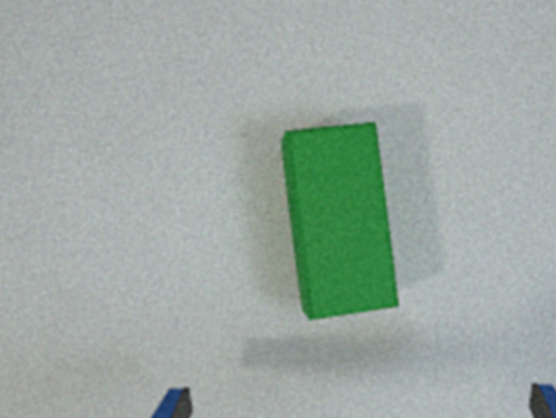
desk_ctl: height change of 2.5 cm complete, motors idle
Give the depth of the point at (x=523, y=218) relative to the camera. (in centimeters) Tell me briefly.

Estimated at 18.7 cm.

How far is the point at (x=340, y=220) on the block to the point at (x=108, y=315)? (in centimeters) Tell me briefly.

Roughly 7.7 cm in a straight line.

